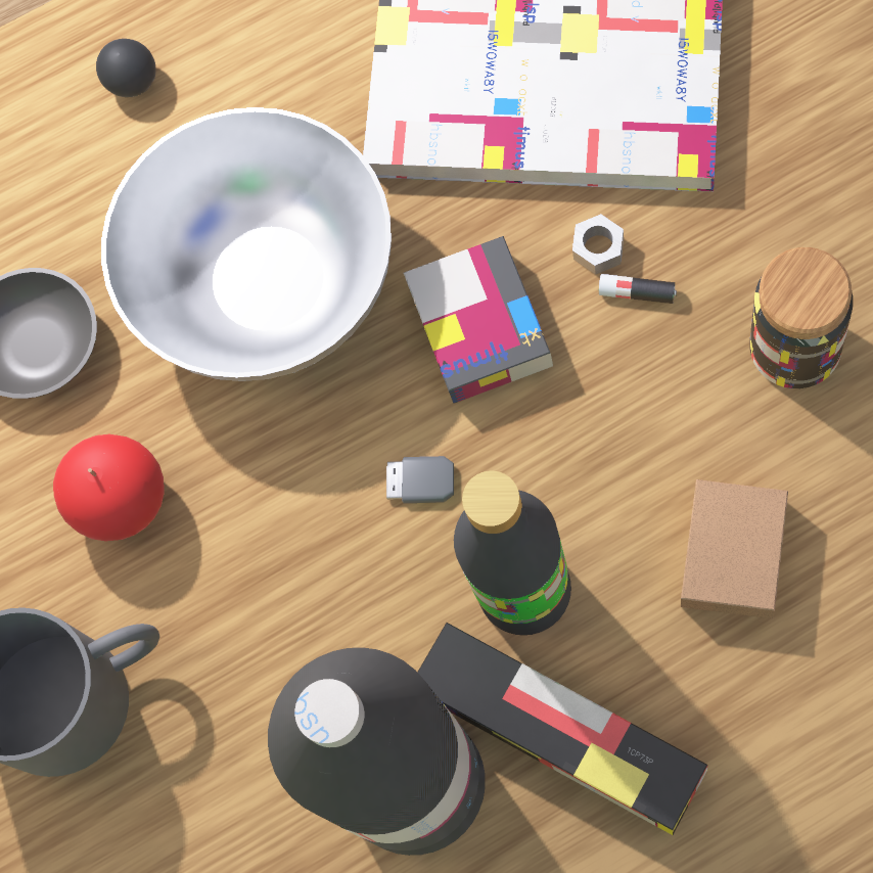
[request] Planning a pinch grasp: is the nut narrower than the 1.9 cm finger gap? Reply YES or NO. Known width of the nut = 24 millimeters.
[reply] NO.
